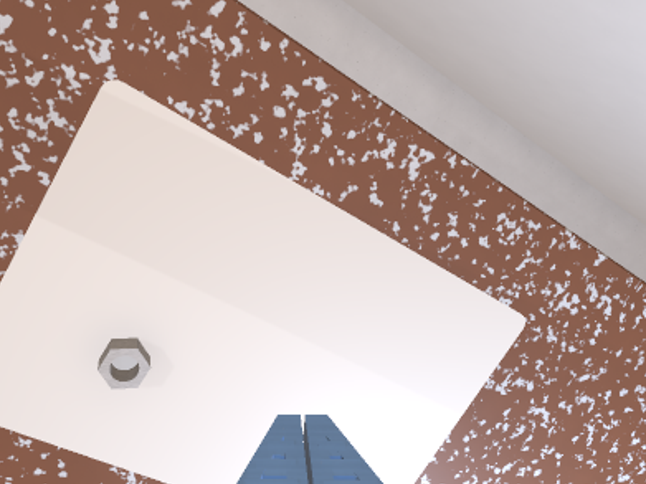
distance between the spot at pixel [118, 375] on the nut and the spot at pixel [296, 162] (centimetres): 20.2
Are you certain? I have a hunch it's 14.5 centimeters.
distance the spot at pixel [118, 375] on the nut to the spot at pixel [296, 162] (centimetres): 20.2
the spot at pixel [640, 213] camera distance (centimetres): 154.3
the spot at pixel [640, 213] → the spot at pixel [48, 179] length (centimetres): 151.3
